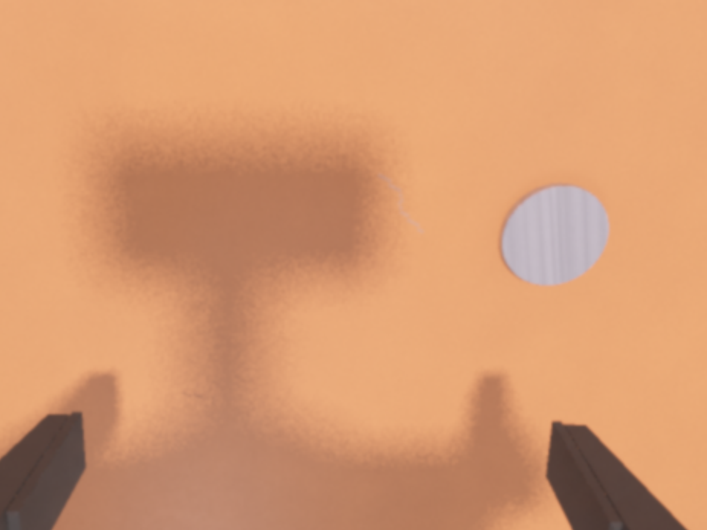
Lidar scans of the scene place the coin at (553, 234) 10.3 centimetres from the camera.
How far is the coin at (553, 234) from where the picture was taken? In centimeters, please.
That's 10.3 centimetres.

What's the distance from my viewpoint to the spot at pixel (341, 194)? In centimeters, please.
9.8 centimetres from the camera.

